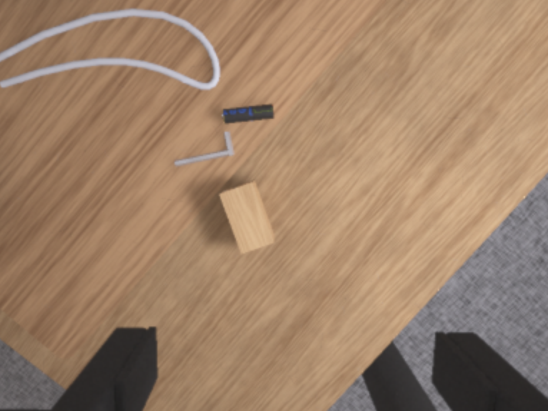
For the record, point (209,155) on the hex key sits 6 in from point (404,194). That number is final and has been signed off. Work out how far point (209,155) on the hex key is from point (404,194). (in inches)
6 in

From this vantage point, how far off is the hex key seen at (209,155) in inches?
13.1 in

